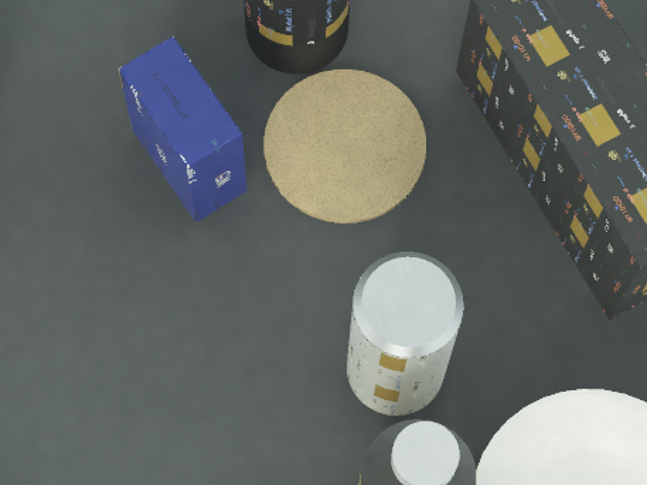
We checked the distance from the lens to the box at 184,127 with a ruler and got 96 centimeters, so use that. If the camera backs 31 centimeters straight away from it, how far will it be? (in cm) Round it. 127 centimeters
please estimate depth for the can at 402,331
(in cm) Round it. 88 centimeters
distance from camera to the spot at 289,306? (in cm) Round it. 102 centimeters
